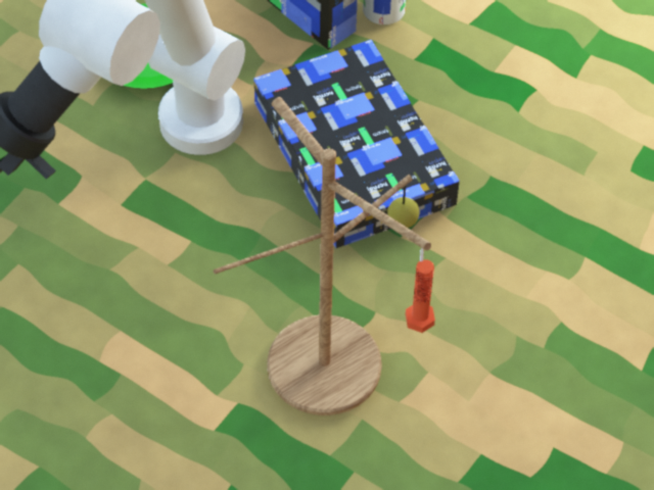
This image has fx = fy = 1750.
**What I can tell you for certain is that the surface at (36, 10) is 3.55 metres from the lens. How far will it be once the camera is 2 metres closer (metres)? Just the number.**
1.55

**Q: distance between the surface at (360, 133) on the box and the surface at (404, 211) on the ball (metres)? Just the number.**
0.49

